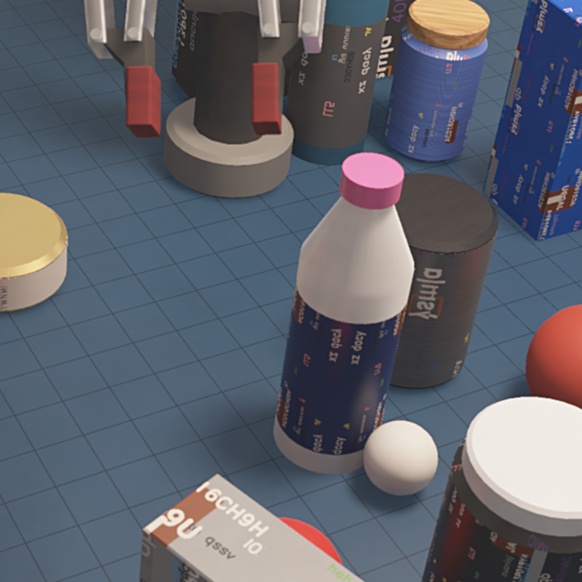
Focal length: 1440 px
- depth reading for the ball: 29.8 in.
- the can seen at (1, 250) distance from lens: 34.3 in.
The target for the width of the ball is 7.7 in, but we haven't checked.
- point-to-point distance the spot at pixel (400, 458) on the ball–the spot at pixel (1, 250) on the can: 10.8 in.
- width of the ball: 1.5 in.
